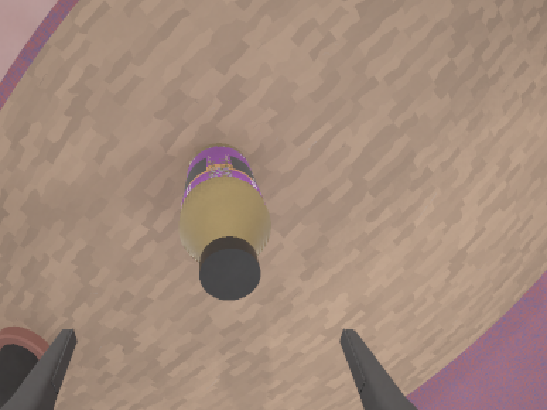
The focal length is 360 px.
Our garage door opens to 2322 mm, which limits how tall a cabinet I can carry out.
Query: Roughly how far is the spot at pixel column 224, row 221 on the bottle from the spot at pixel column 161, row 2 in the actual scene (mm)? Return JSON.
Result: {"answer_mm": 210}
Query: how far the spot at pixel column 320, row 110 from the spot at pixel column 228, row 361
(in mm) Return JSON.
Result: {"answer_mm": 311}
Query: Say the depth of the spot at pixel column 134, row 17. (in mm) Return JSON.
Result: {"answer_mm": 270}
